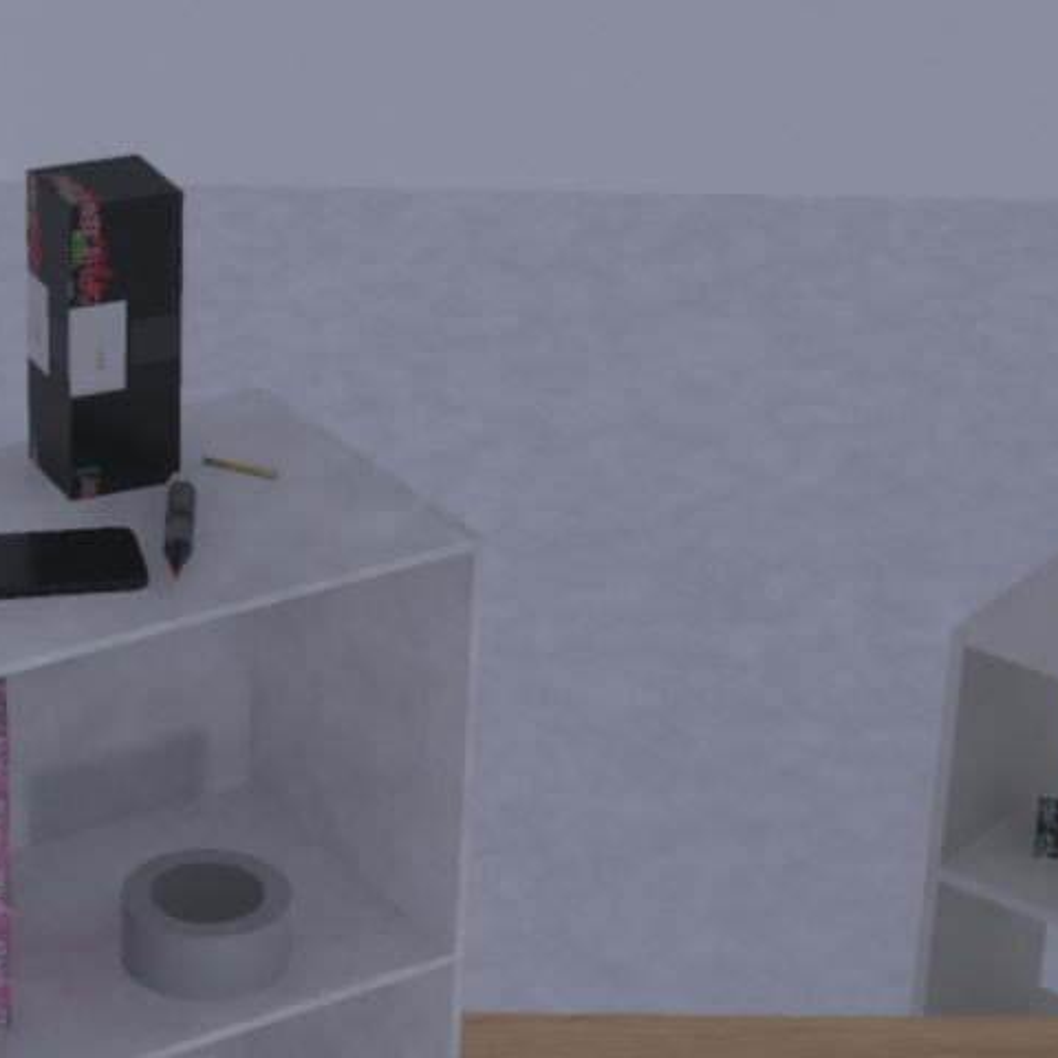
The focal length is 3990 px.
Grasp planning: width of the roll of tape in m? 0.11 m
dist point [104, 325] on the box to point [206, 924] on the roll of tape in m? 0.39 m
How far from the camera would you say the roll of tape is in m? 2.55 m
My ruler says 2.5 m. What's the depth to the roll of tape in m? 2.5 m
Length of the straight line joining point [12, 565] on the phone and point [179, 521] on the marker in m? 0.11 m
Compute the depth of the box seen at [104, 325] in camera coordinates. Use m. 2.42 m
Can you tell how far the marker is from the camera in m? 2.41 m
